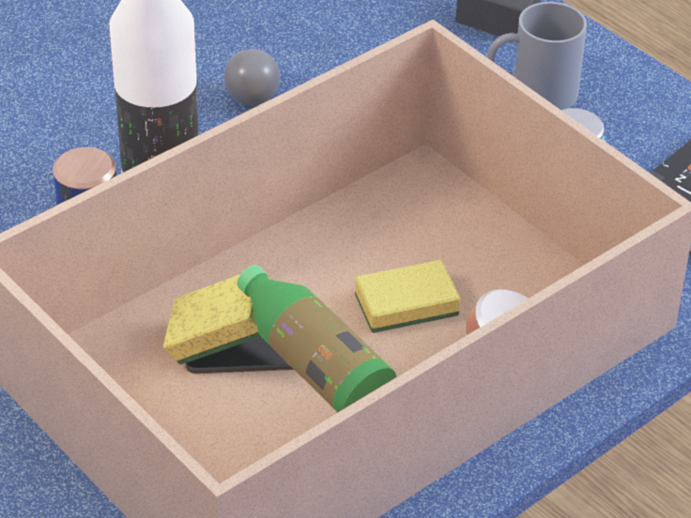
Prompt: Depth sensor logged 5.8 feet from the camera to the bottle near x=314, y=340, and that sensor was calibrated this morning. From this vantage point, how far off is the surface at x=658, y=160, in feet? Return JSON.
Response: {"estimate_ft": 7}

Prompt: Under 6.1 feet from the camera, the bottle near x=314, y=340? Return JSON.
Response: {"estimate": true}

